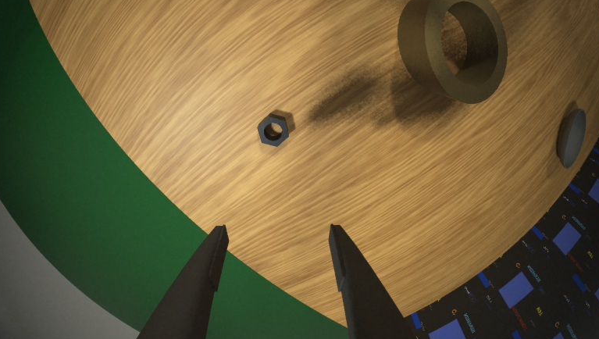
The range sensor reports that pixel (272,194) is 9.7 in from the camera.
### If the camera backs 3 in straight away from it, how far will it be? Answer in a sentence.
That comes to 12.7 in.

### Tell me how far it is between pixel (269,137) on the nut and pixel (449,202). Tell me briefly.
10.2 in

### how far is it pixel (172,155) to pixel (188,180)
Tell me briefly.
Straight line: 1.3 in.

